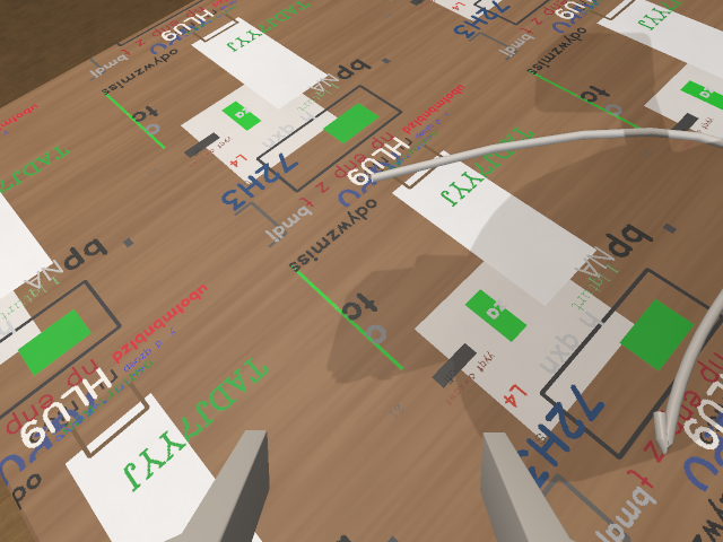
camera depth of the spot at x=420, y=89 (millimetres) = 238
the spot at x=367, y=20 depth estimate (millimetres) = 268
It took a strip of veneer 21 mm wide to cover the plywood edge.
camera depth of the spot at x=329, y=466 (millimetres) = 153
